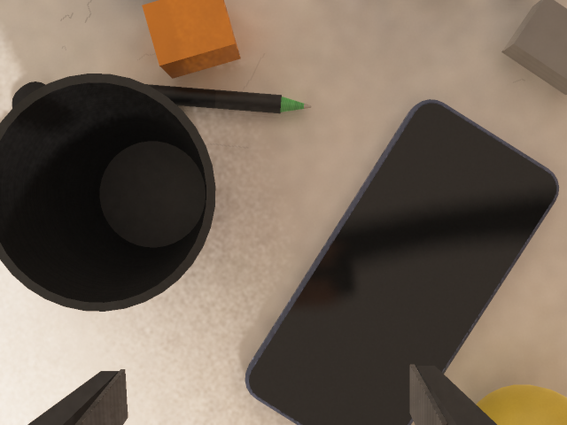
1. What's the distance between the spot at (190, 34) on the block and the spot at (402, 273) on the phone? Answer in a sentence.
Between the spot at (190, 34) on the block and the spot at (402, 273) on the phone, the distance is 13.9 cm.
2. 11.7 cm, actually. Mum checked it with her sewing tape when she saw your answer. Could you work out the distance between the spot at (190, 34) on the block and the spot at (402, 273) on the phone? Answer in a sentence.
The straight-line distance between the spot at (190, 34) on the block and the spot at (402, 273) on the phone is 11.7 cm.
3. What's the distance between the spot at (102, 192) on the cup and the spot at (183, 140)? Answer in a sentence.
In the real scene, the spot at (102, 192) on the cup and the spot at (183, 140) are separated by 5.1 cm, point to point.
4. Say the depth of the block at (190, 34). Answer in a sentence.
The block at (190, 34) sits 19.3 cm from the camera.
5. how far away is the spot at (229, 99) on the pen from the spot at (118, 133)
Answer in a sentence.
The 3D distance between the spot at (229, 99) on the pen and the spot at (118, 133) comes to 4.3 cm.
